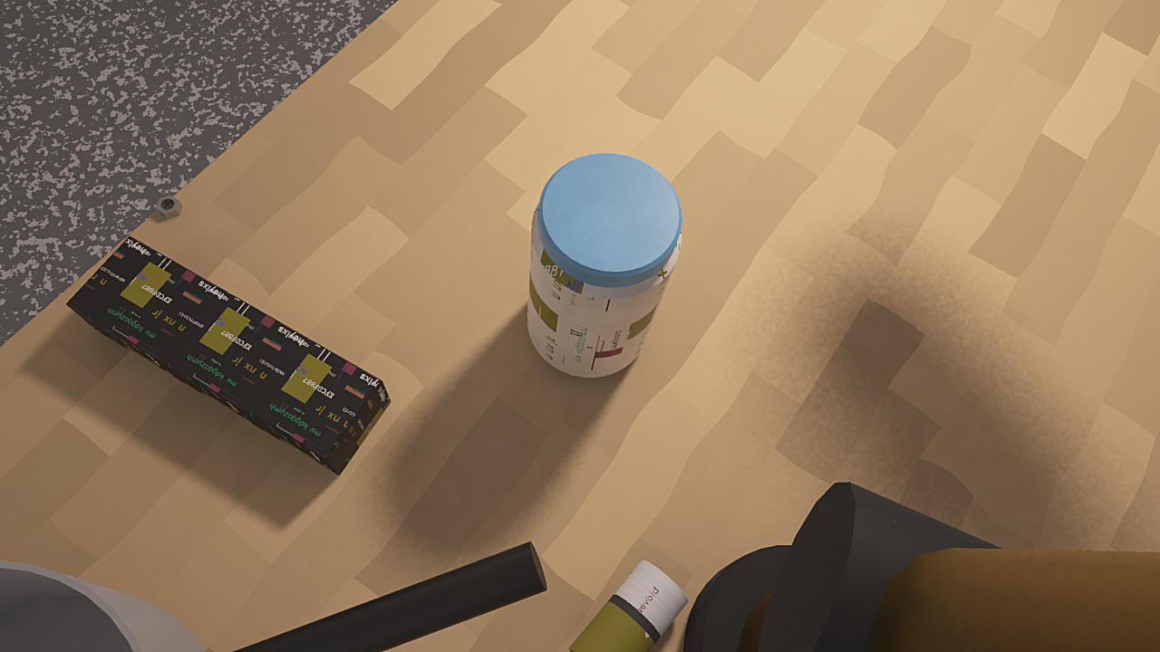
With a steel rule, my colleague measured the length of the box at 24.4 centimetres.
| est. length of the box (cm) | 24.4 |
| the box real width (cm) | 7.4 |
